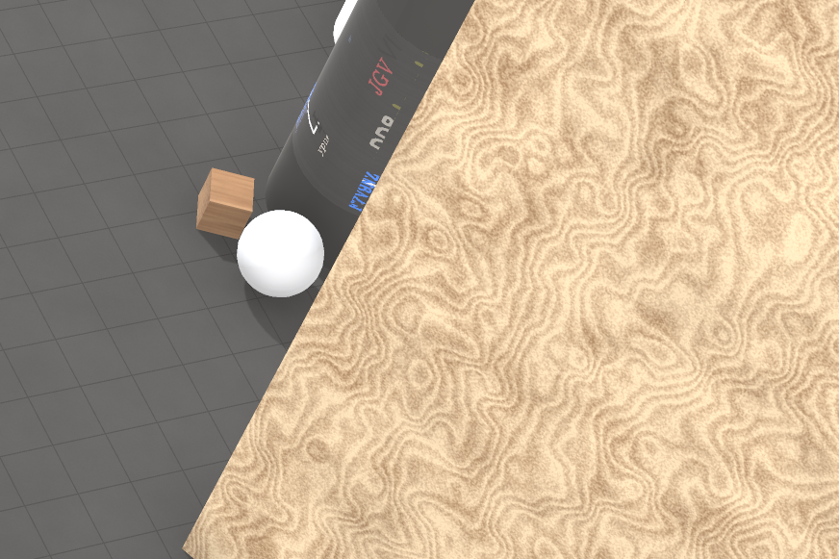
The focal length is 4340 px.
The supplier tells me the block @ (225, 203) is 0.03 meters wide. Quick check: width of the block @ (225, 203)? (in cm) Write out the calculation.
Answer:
Real size ≈ 3.0 cm, as given
Answer: 3.0 cm
